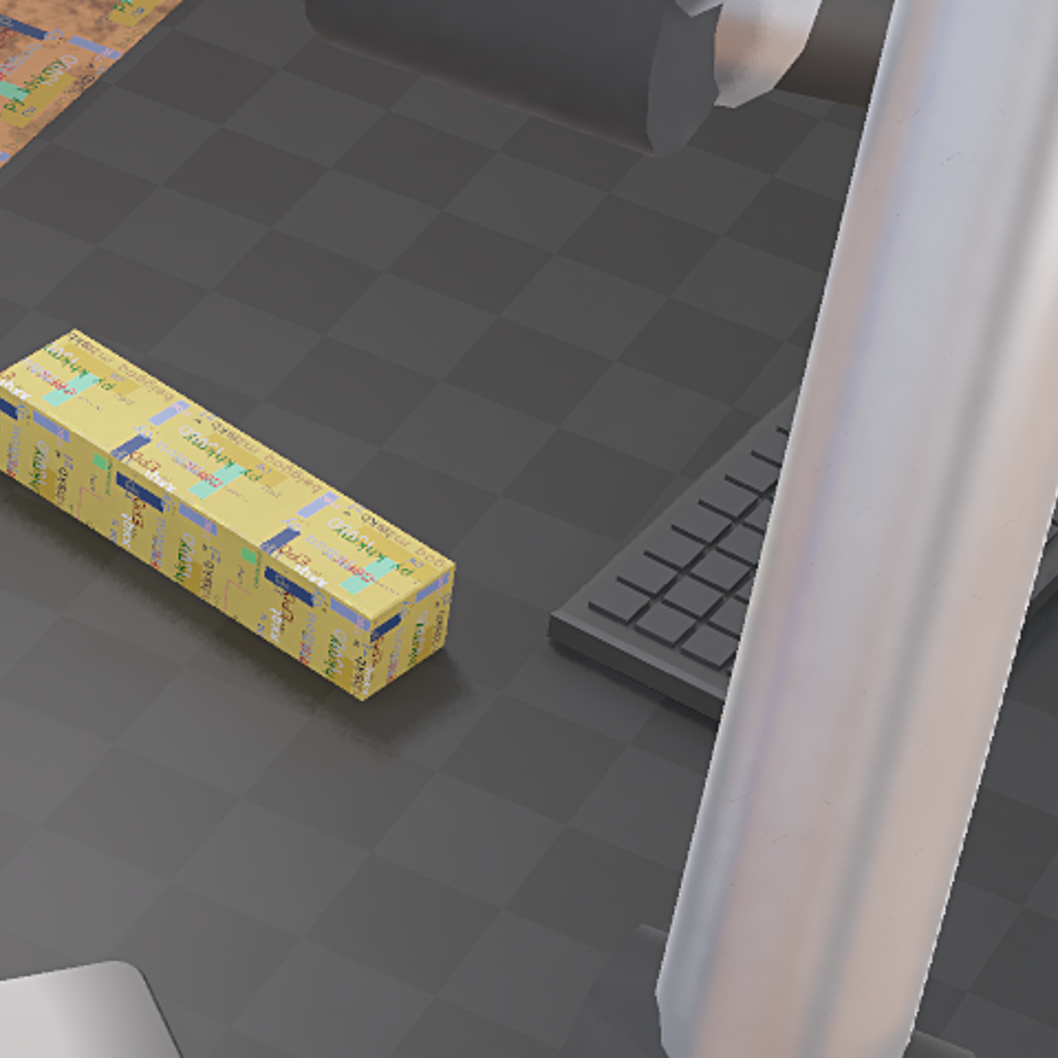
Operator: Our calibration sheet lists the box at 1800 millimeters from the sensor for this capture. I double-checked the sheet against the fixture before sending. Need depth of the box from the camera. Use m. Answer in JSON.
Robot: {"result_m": 1.8}
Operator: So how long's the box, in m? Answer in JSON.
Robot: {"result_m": 0.19}
